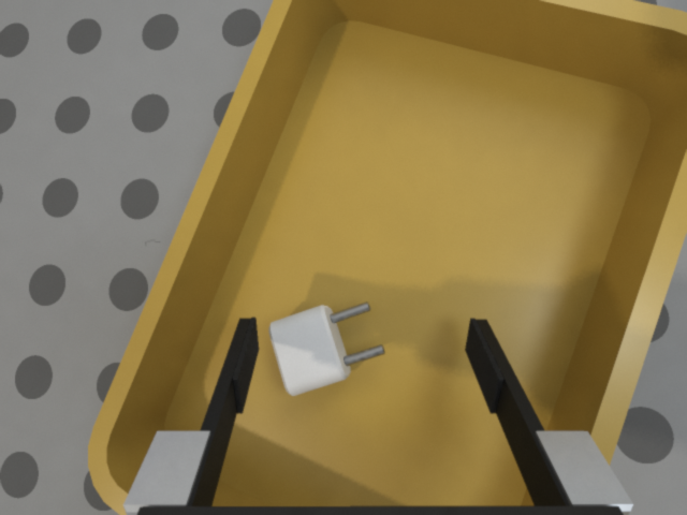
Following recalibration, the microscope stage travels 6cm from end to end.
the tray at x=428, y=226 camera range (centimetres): 20
